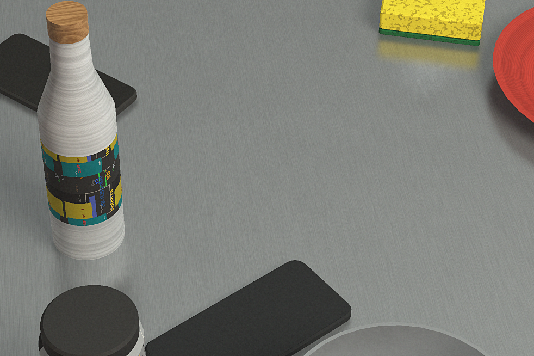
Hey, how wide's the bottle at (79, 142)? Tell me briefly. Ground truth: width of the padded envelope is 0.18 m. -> Around 0.059 m across.
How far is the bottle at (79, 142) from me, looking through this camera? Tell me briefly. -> Maybe 1.086 m.
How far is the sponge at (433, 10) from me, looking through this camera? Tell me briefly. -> Close to 1.4 m.
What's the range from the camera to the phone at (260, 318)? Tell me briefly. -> Approximately 1.119 m.
